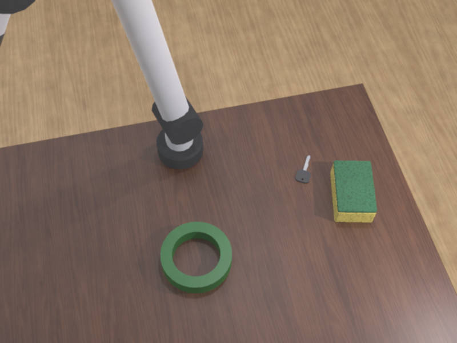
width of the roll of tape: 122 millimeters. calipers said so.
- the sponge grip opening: 76 millimeters.
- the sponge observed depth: 1121 millimeters.
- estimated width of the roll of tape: 122 millimeters.
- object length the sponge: 115 millimeters.
